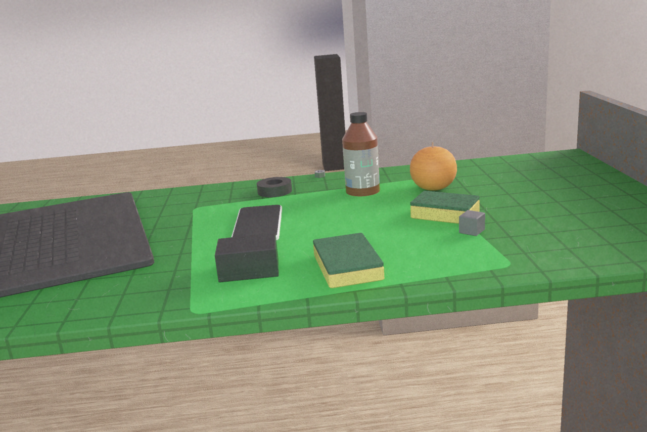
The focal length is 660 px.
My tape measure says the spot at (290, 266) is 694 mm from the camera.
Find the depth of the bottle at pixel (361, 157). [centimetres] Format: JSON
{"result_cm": 87}

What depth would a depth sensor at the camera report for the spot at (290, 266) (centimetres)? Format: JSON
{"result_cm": 69.4}

